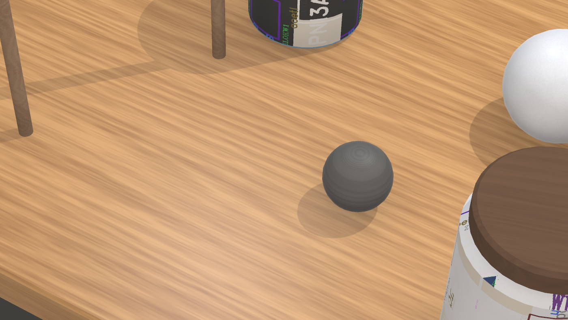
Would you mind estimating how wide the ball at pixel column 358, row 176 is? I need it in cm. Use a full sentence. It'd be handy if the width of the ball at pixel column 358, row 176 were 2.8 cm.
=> The ball at pixel column 358, row 176 measures 3.9 cm across.
